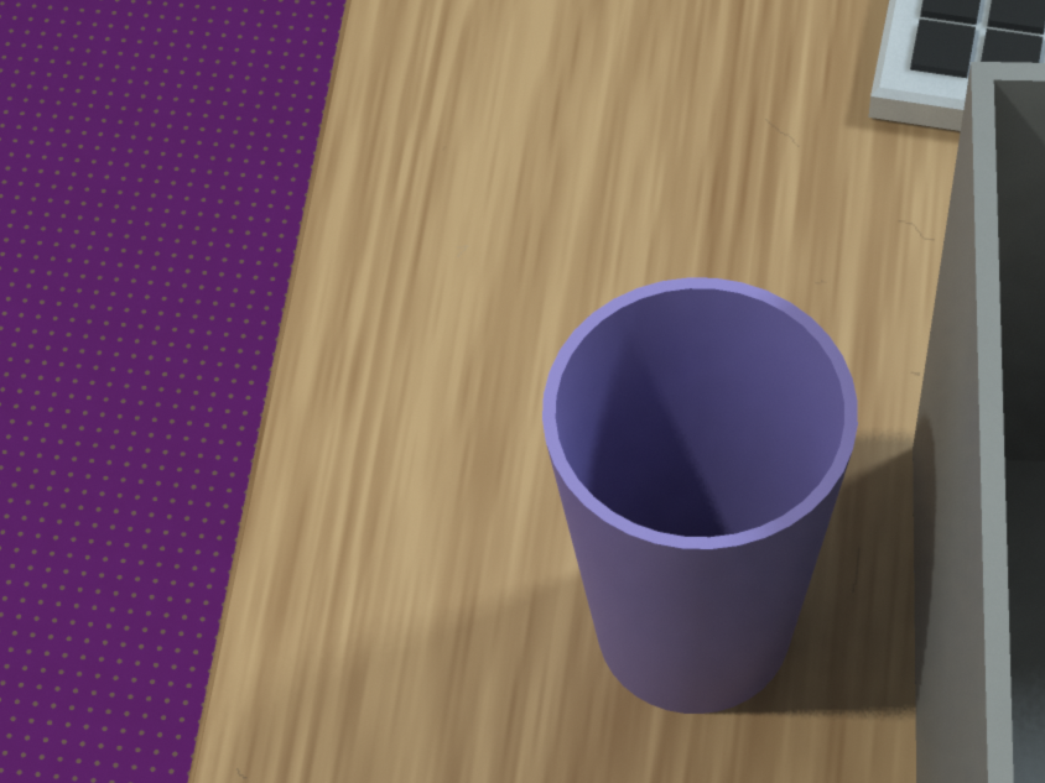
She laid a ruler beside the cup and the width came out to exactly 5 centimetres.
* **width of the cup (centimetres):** 5
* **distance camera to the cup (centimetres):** 56
